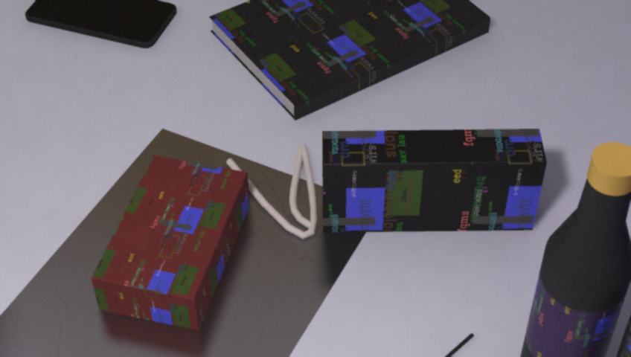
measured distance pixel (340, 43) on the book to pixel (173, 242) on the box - 0.31 m
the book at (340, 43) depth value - 1.07 m
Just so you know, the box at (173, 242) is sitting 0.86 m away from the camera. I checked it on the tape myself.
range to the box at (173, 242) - 0.86 m
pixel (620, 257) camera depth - 0.7 m
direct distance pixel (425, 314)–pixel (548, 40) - 0.37 m
